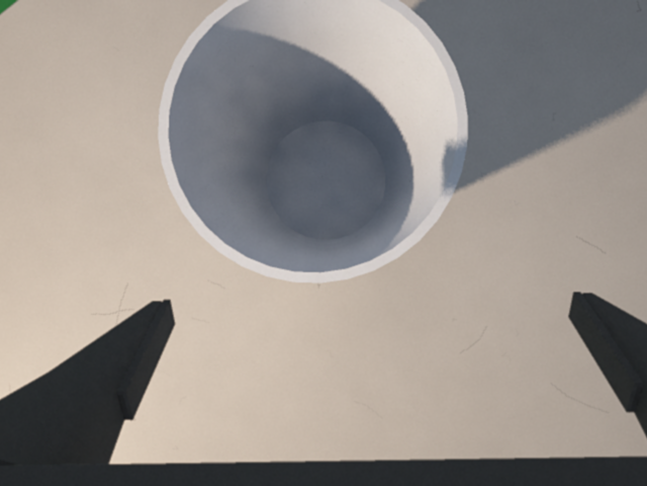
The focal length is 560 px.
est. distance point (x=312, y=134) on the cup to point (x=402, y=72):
9 cm
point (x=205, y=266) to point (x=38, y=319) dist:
9 cm
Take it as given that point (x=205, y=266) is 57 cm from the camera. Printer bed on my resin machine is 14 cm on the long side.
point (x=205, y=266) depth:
57 cm
